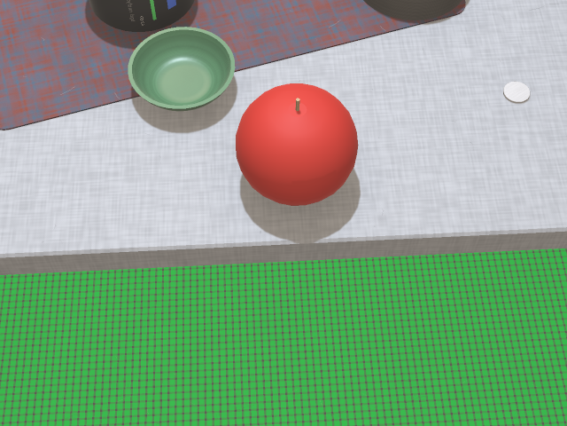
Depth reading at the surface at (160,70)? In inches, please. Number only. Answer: 27.3
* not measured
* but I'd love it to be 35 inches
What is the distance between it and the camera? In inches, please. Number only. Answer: 27.3
